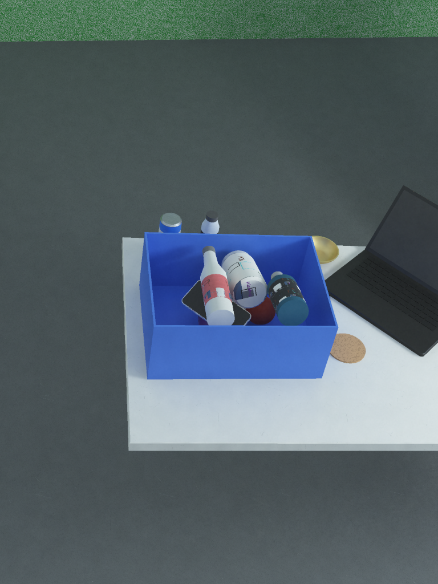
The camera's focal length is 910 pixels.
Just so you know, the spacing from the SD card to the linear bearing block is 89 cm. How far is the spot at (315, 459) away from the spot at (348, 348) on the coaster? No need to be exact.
78 cm
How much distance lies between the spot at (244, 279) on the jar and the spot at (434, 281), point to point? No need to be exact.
58 cm
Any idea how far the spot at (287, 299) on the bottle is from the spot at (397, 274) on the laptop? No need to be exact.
52 cm
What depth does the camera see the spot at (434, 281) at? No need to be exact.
233 cm
